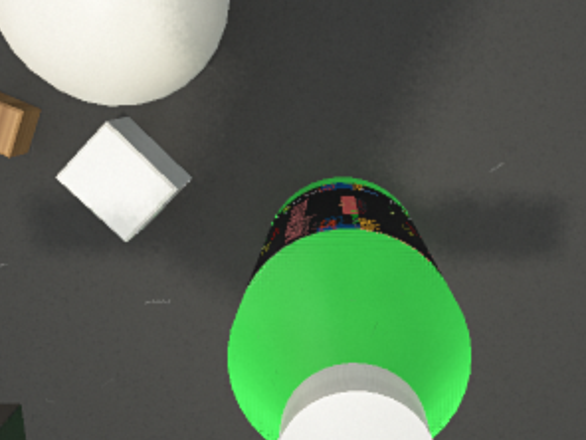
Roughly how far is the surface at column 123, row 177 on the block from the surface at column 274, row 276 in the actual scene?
My estimate is 4.1 inches.
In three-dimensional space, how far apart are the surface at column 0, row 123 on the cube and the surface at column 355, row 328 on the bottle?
About 6.9 inches apart.
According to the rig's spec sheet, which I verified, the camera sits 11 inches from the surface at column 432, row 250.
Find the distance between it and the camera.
11 inches, going by the figure you gave.
